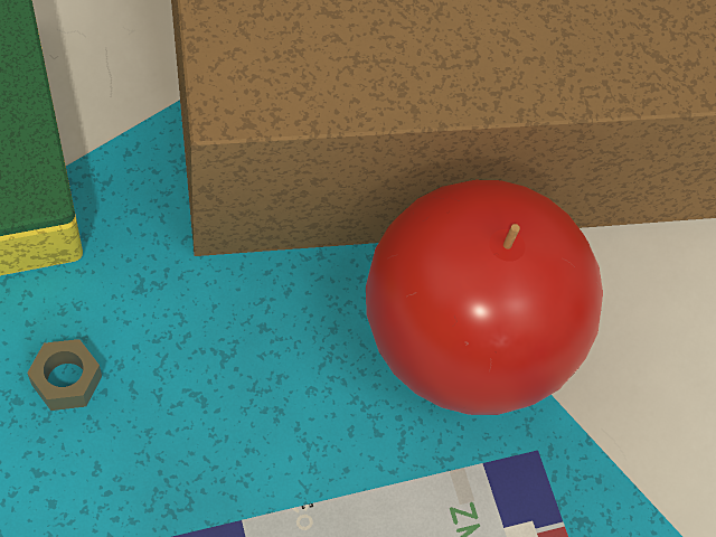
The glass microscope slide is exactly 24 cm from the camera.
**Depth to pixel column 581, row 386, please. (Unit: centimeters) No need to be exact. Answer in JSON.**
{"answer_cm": 39}

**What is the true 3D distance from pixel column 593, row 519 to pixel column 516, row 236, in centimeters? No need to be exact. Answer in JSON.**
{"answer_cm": 10}

